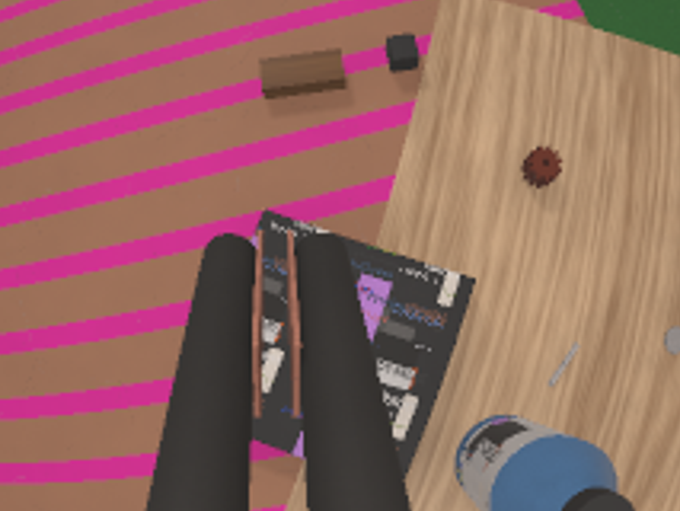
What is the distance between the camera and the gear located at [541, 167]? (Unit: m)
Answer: around 0.354 m
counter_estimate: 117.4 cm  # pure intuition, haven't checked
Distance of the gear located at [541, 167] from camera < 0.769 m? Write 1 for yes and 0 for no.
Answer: 1
